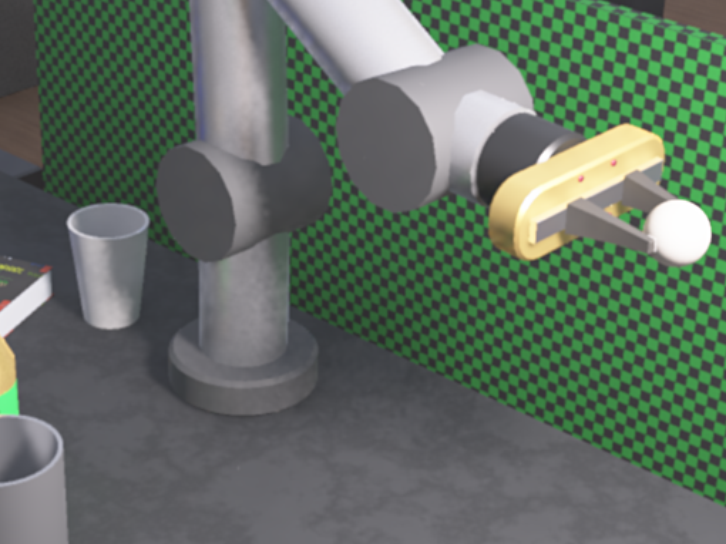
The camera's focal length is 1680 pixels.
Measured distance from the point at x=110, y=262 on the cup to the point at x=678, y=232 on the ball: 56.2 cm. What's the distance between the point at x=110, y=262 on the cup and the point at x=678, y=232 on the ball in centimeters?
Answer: That's given as 56.2 cm.
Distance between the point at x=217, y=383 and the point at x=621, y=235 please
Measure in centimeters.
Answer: It comes to 41.5 cm.
